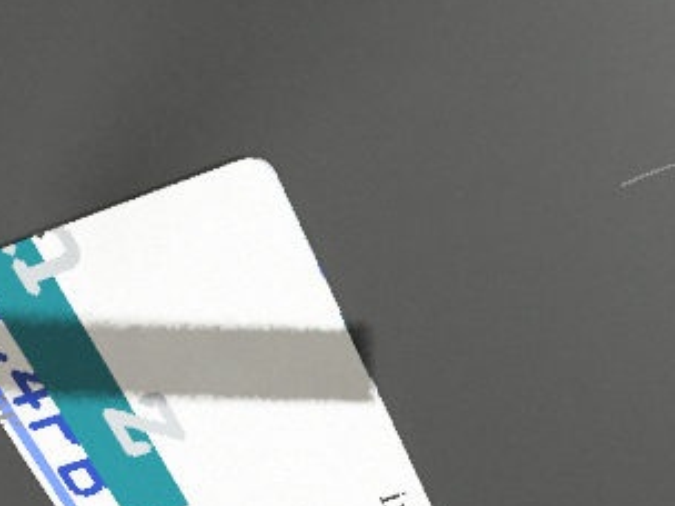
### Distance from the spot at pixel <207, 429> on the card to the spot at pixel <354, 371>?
2.4 centimetres

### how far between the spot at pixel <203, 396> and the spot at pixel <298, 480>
2 centimetres

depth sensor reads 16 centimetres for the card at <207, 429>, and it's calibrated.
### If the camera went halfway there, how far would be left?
8 centimetres

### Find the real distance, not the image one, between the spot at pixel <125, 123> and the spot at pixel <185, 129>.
0.8 centimetres

